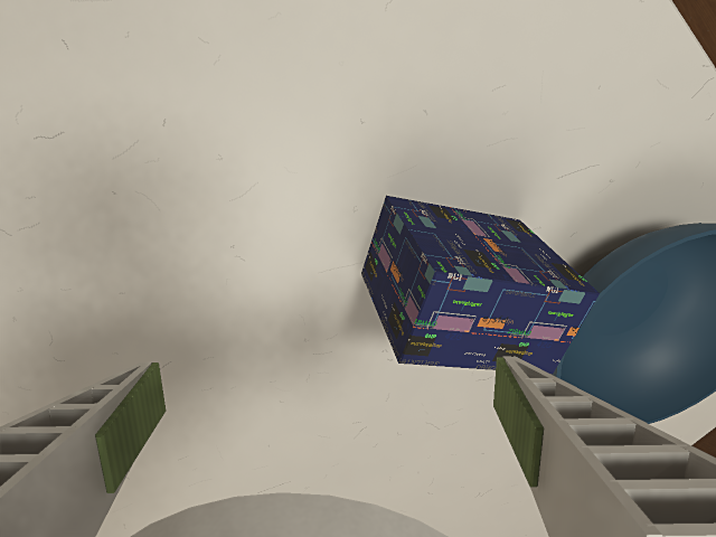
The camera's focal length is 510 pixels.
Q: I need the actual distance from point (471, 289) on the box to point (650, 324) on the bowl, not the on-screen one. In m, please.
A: 0.247 meters.
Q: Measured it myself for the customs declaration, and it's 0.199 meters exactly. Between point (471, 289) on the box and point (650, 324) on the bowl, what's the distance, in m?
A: 0.199 meters.
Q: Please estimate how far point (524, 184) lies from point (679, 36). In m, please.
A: 0.092 meters.
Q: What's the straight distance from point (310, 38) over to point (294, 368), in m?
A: 0.171 meters.
